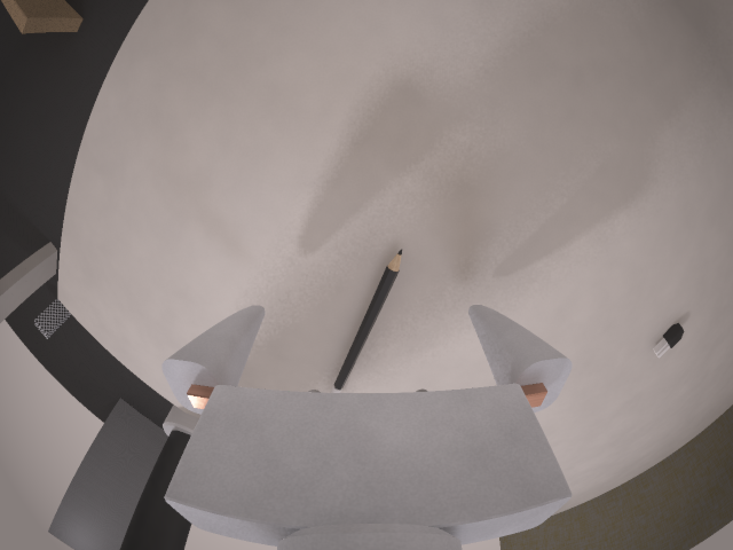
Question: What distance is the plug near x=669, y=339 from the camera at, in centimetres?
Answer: Approx. 16.3 cm

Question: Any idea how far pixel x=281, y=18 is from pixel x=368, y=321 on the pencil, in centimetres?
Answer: Approx. 16.6 cm

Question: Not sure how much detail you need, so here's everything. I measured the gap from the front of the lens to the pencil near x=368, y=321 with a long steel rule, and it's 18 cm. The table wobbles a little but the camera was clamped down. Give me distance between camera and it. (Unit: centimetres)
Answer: 18 cm

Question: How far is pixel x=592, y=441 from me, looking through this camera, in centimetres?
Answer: Approx. 28 cm

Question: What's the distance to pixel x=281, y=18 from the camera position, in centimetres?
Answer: Approx. 10.2 cm

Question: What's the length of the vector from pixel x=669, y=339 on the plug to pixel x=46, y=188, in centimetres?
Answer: Approx. 221.6 cm

